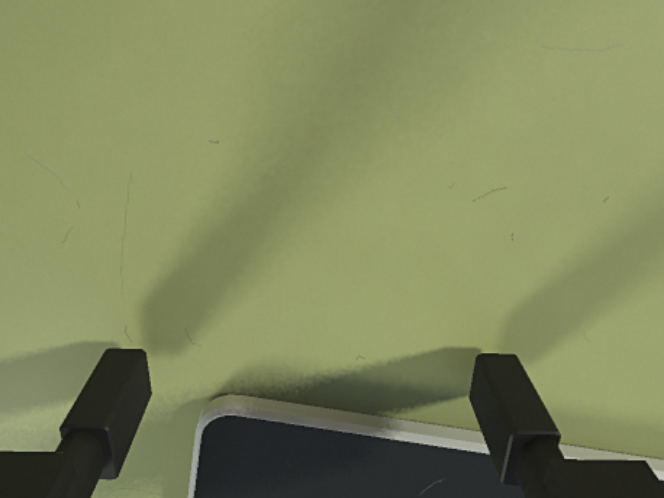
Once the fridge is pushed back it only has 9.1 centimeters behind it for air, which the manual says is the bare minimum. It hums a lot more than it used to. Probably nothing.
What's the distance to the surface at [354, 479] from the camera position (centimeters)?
The depth of the surface at [354, 479] is 16.1 centimeters.
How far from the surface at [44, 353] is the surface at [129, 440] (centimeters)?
Between the surface at [129, 440] and the surface at [44, 353], the distance is 4.2 centimeters.
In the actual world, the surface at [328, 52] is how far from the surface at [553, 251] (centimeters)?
From the surface at [328, 52] to the surface at [553, 251] it is 7.5 centimeters.
